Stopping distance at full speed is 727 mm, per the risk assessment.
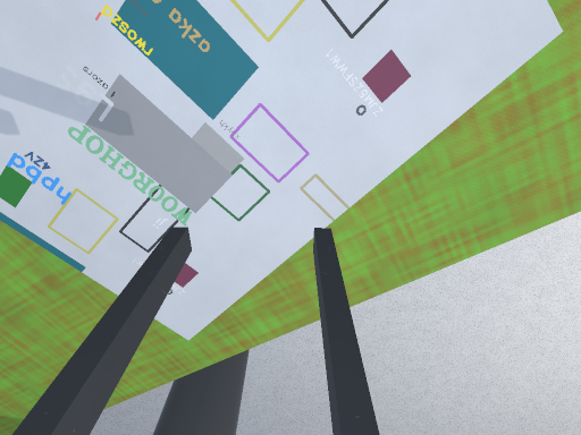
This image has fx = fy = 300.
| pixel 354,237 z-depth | 196 mm |
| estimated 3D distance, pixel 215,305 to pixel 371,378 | 1714 mm |
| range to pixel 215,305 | 222 mm |
